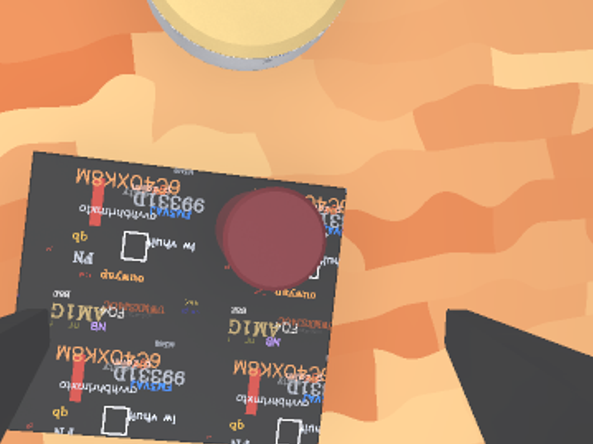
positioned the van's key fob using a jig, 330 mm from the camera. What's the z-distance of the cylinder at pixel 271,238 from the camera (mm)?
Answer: The depth is 202 mm.
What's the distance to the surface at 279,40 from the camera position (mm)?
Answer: Around 276 mm.
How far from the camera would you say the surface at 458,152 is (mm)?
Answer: The surface at 458,152 sits about 323 mm away.
